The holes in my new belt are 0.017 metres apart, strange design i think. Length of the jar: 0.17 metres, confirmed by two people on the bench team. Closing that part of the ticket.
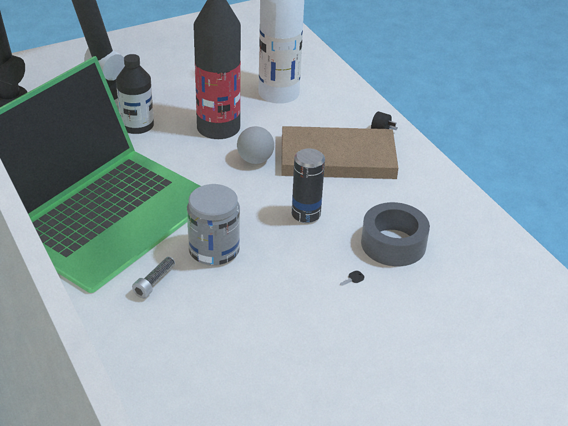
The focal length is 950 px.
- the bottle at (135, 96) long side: 0.2 metres
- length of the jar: 0.17 metres
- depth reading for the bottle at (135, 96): 2.3 metres
